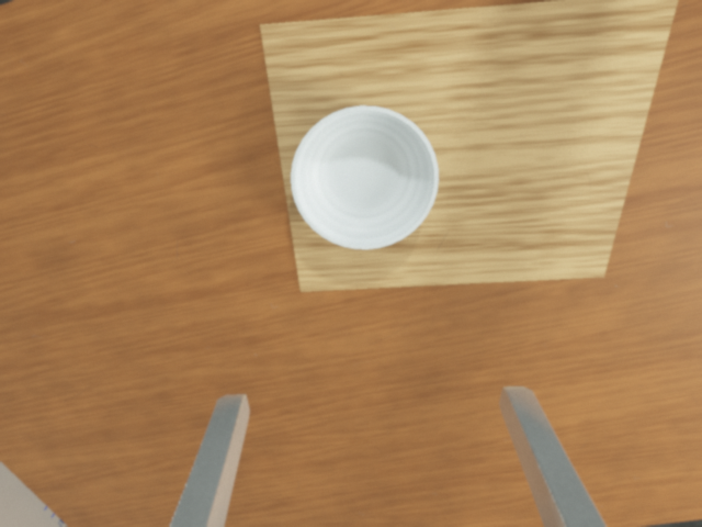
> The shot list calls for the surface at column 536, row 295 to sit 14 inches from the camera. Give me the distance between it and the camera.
16.4 inches
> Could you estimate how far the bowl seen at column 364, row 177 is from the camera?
14 inches
